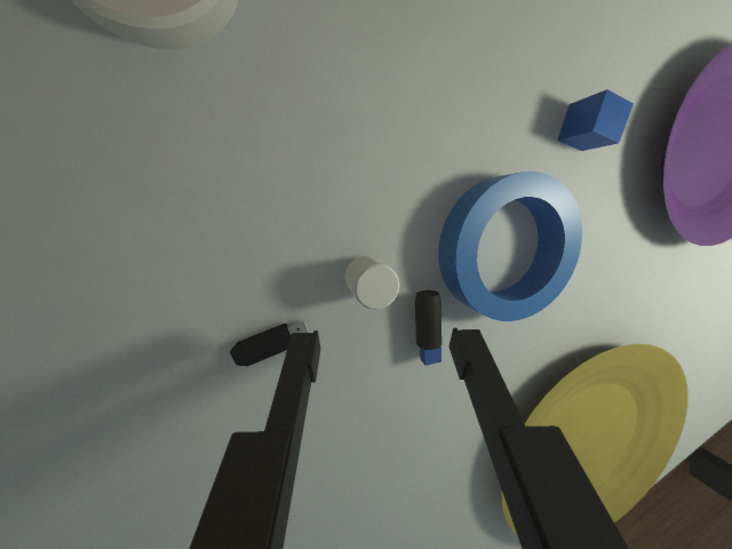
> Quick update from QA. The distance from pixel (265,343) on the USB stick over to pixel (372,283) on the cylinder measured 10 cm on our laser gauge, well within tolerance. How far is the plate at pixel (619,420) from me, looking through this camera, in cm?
36.9 cm
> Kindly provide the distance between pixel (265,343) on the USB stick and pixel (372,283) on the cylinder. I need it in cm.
10 cm
